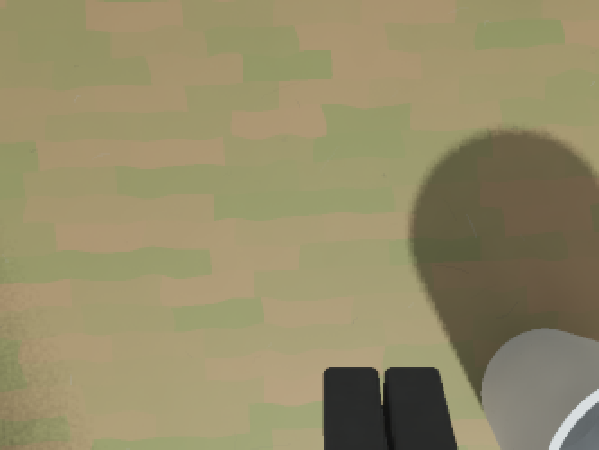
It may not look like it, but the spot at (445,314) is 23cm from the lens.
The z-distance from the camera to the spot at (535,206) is 23cm.
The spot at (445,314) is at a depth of 23cm.
